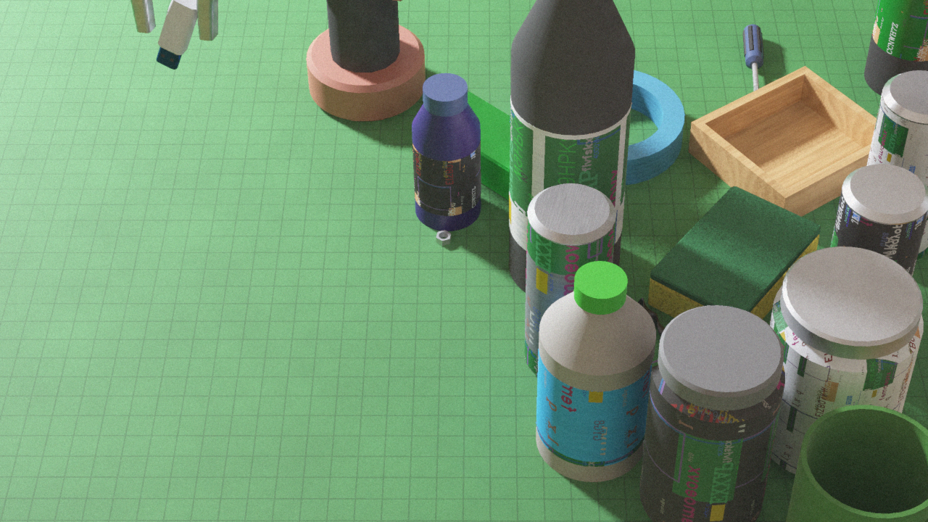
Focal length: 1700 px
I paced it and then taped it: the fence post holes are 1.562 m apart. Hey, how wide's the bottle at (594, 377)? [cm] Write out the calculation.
Distance ≈ 99.6 cm
Endpoints: (538, 369), (650, 373)
Size in the image = √((650 − 538)² + (373 − 369)²) = 112 px
Real size = distance × size in the image ÷ focal length = 99.6 × 112 ÷ 1700 = 6.6 cm
